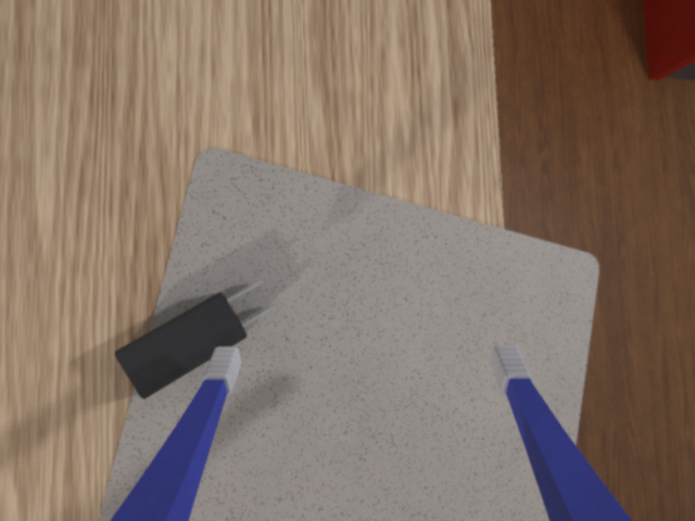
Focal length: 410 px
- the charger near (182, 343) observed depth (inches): 6.8
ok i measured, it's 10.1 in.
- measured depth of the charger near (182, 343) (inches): 10.1
